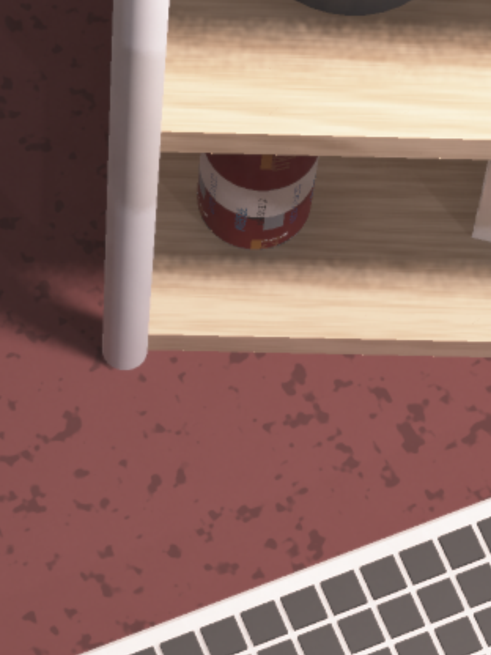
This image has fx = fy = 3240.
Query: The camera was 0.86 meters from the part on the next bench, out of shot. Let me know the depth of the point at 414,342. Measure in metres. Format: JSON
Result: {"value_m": 1.48}
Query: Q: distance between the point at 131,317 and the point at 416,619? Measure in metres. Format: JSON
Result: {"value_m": 0.18}
